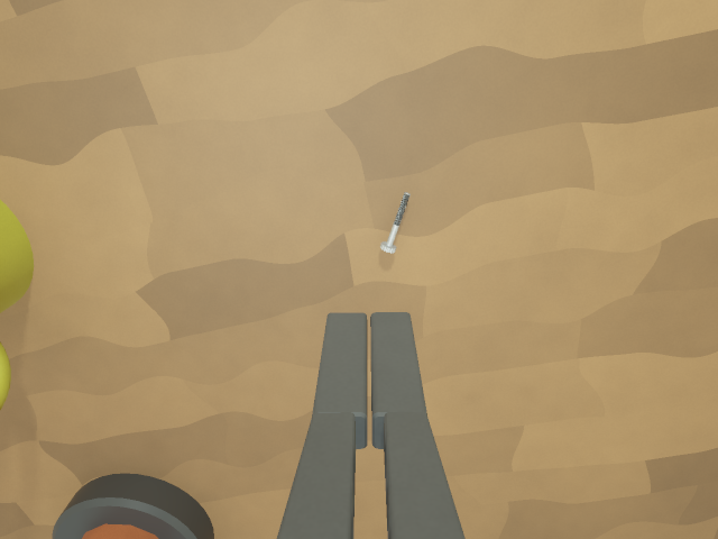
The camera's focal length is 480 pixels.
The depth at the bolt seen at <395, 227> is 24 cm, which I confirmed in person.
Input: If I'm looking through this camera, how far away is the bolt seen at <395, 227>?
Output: 24 cm
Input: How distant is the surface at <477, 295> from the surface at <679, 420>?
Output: 14.9 cm
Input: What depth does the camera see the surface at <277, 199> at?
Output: 24.3 cm
